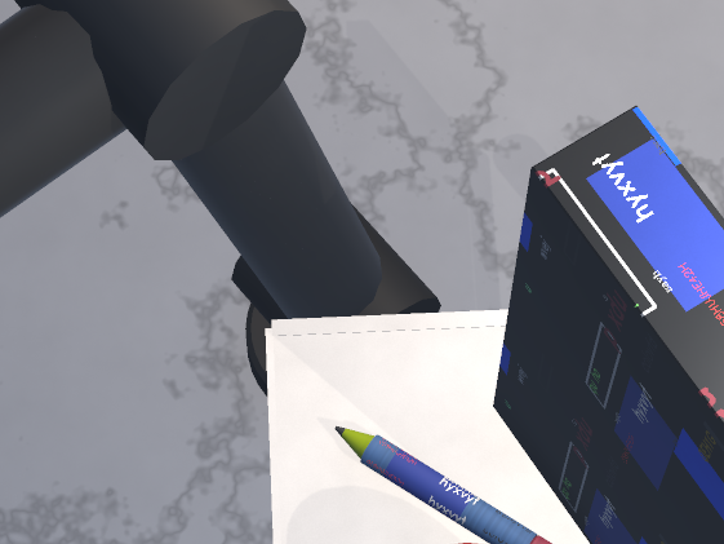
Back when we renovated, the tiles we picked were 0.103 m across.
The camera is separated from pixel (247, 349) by 1.751 m.
